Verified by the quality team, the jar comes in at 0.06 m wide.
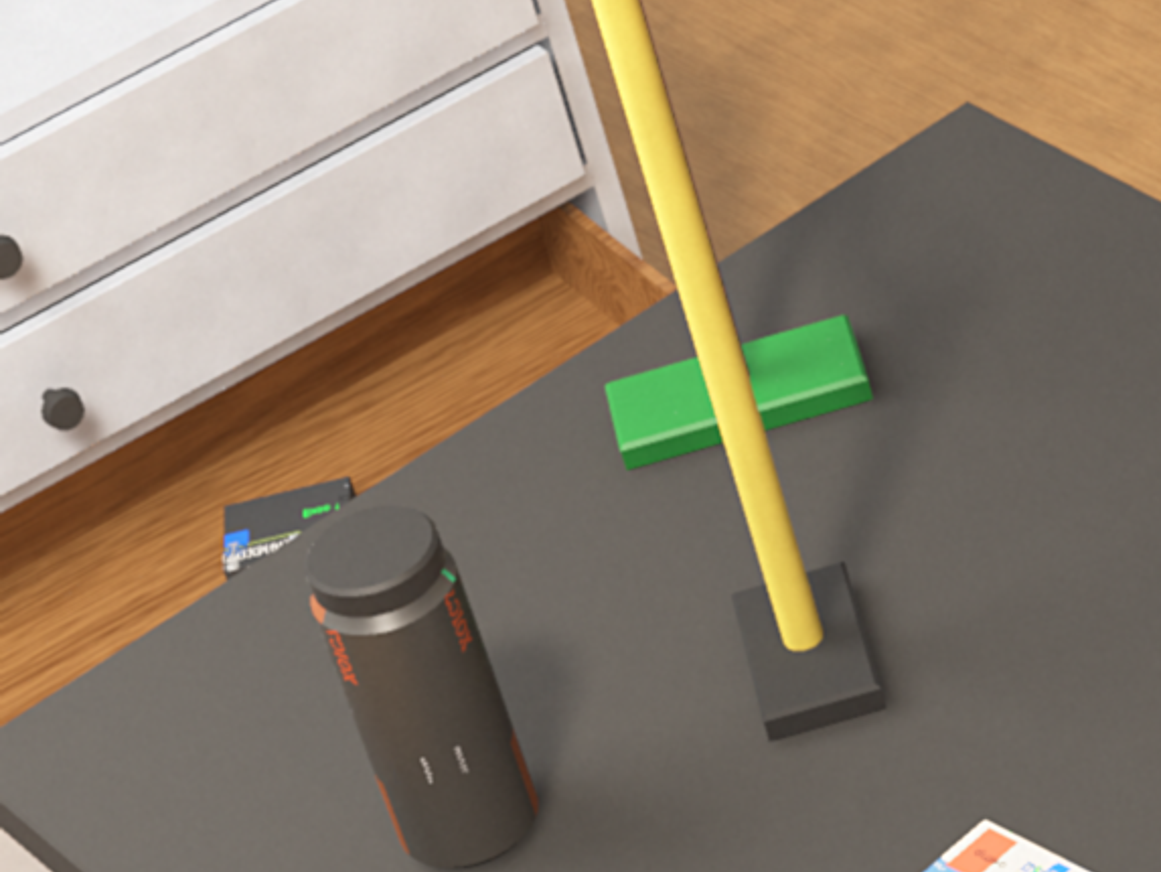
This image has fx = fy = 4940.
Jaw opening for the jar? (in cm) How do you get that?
Physical size = 6.0 cm (as stated)
Answer: 6.0 cm
